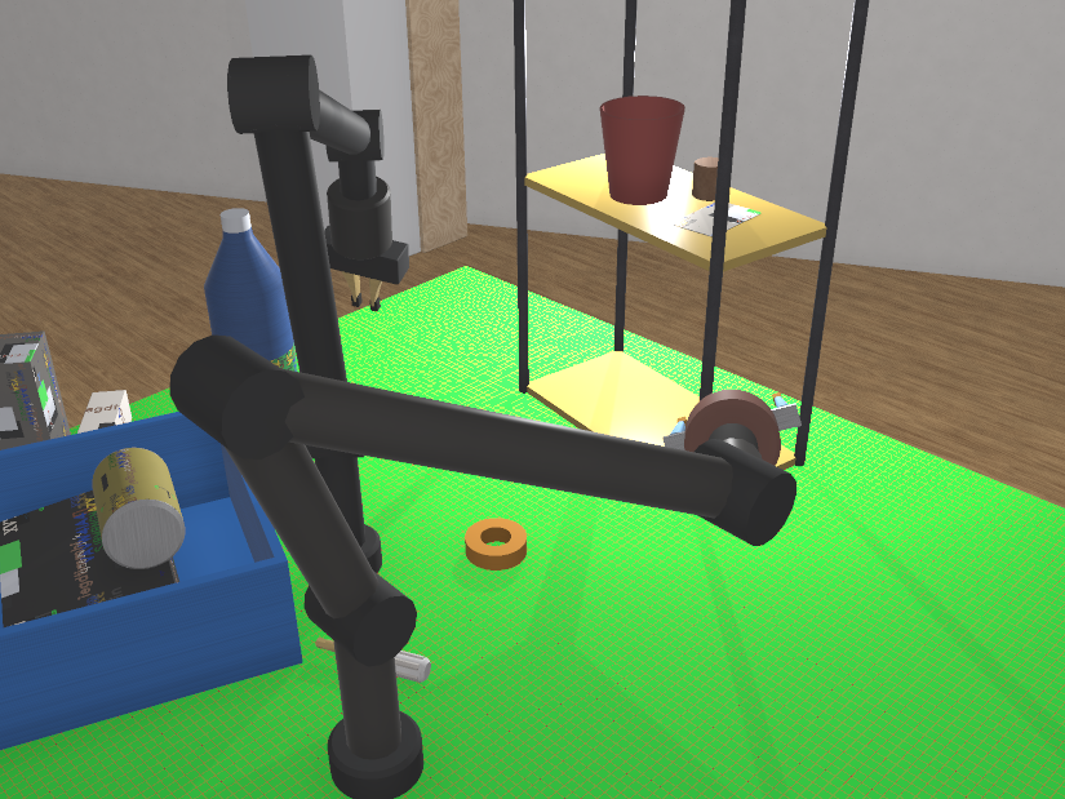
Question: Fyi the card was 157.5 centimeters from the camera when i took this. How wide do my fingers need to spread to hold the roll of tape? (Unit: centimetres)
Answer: 8.3 centimeters

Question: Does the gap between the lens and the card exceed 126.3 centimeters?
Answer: Yep.

